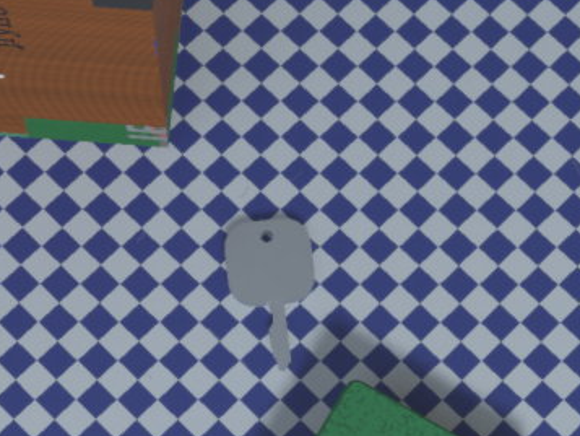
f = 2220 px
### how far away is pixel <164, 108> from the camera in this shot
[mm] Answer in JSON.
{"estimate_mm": 701}

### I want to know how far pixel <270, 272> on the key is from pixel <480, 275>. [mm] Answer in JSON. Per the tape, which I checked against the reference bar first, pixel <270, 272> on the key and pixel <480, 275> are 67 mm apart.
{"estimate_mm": 67}

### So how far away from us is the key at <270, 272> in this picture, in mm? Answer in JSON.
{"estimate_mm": 705}

